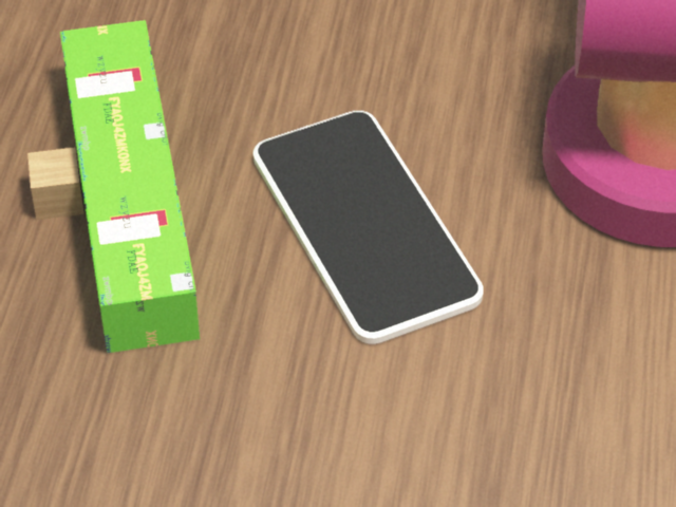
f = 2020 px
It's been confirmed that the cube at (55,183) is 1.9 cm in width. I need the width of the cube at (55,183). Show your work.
Real size = 1.9 cm, as given
There's nothing to calculate: the width is 1.9 cm.
